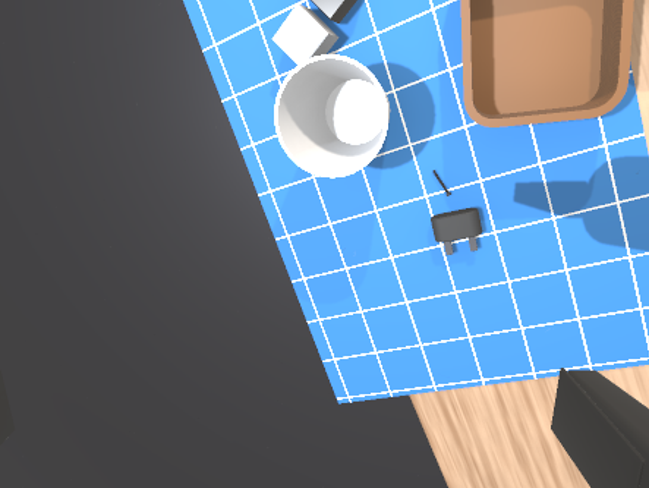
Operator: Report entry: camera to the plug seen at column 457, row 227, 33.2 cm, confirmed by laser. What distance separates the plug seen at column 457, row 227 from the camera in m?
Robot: According to the information above, 0.332 m.
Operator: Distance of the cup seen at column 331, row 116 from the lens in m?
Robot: 0.346 m from the camera.
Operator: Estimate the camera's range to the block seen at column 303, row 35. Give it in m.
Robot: That's 0.31 m.
